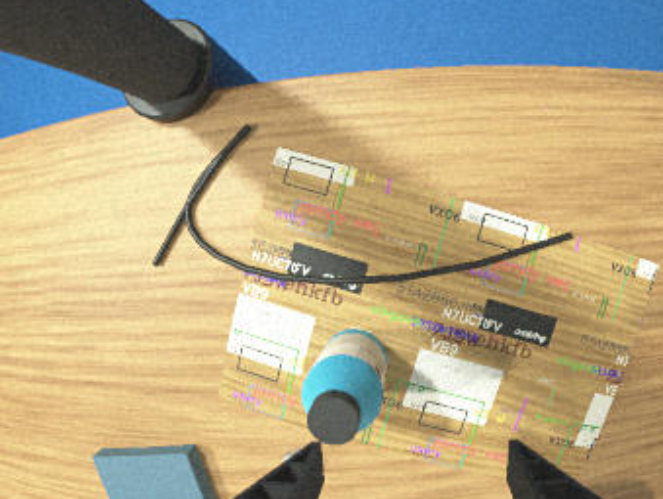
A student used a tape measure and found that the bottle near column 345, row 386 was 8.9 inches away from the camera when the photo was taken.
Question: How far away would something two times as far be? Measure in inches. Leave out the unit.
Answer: 17.8

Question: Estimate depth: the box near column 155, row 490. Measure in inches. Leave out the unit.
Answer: 12.9

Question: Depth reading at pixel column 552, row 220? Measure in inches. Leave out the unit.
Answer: 11.3

